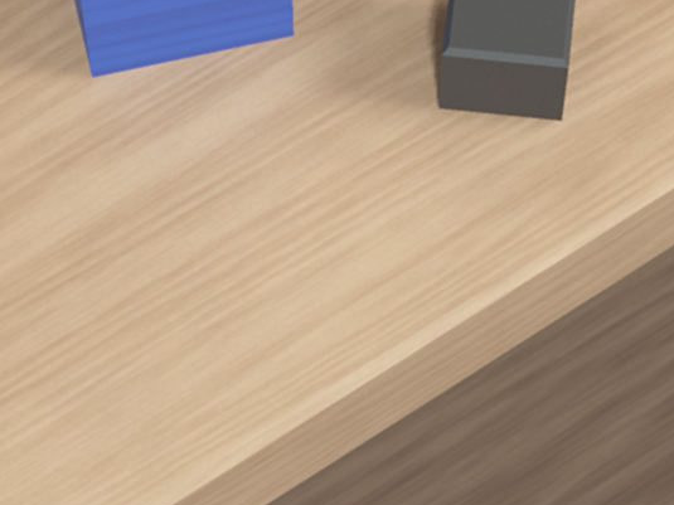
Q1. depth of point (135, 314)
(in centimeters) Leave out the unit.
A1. 56.1

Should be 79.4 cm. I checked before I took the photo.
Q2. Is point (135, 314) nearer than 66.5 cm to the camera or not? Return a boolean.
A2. False

